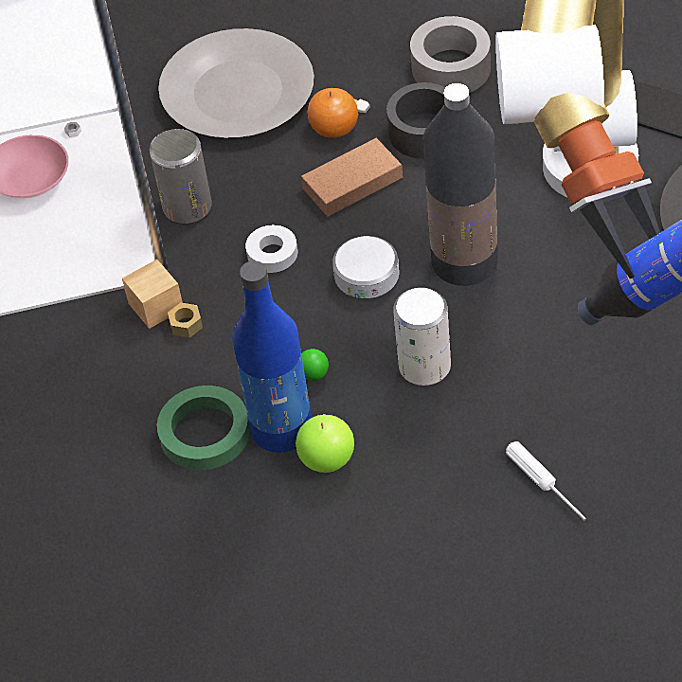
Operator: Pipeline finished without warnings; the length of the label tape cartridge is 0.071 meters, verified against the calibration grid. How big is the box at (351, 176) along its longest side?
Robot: About 0.13 meters
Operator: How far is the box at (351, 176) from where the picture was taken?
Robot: About 2.65 meters
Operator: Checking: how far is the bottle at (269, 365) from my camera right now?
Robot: About 2.27 meters
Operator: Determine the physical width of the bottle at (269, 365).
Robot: About 0.07 meters
